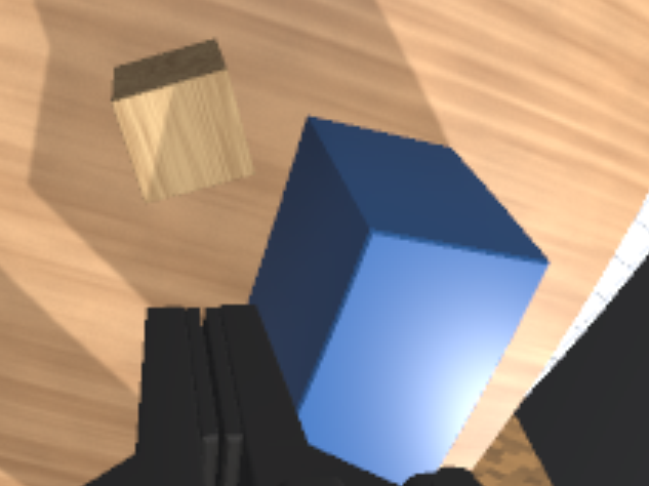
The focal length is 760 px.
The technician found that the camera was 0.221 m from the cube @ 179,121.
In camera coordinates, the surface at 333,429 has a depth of 0.231 m.
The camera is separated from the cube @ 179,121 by 0.221 m.
